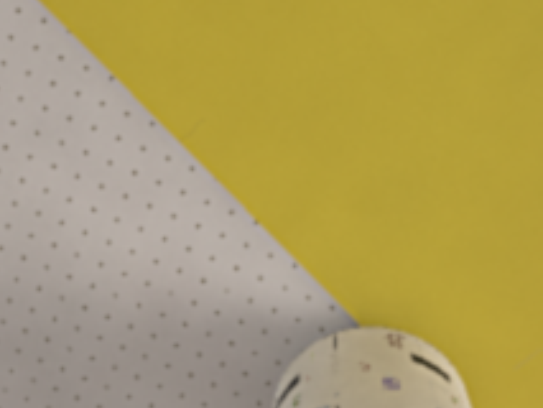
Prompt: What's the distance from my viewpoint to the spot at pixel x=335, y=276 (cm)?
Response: Approx. 30.4 cm.

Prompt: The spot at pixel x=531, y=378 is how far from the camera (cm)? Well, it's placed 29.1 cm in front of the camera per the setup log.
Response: 29.1 cm.

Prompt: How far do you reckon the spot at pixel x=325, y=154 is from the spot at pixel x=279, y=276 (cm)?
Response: Approx. 4.2 cm.

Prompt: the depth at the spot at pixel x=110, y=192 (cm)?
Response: Approx. 28.4 cm.

